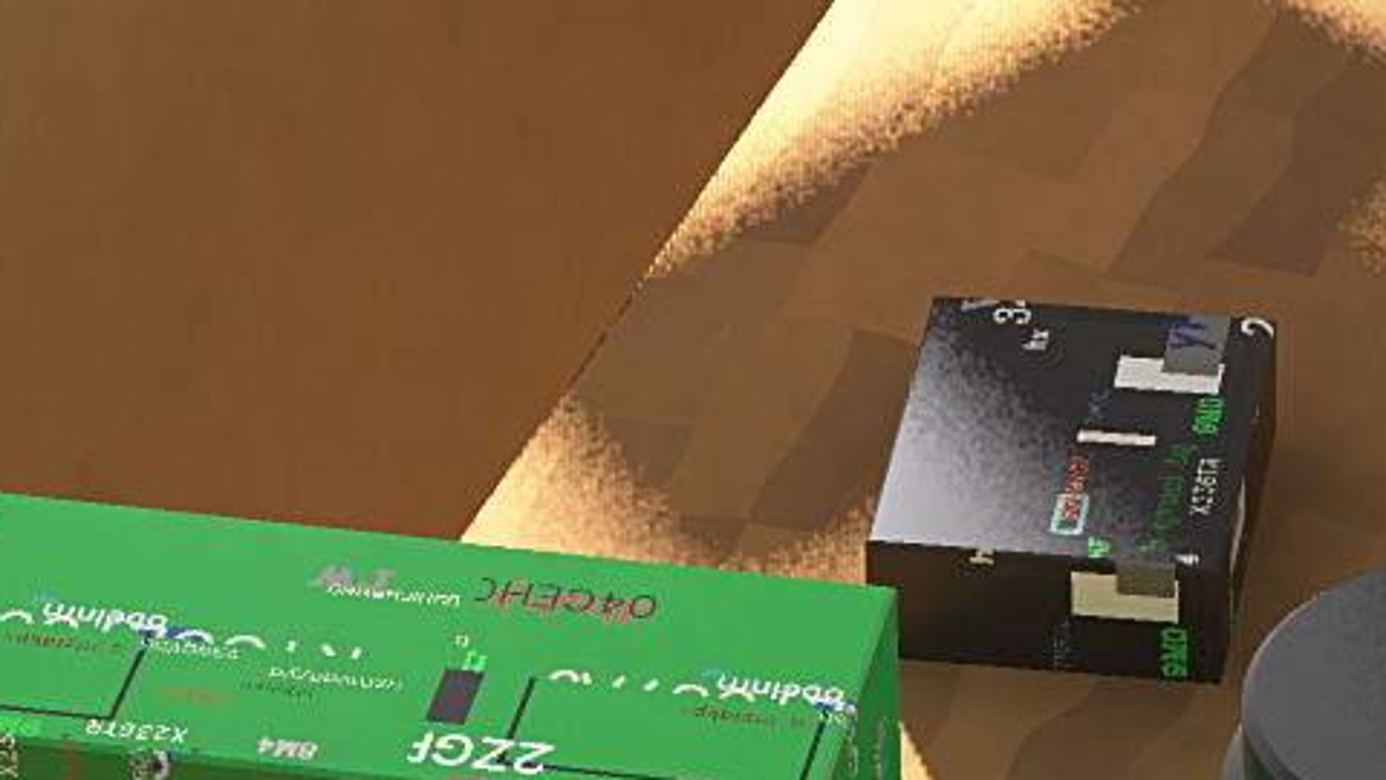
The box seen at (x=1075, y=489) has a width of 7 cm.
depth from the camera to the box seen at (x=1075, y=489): 157 cm.
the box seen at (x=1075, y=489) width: 7 cm.
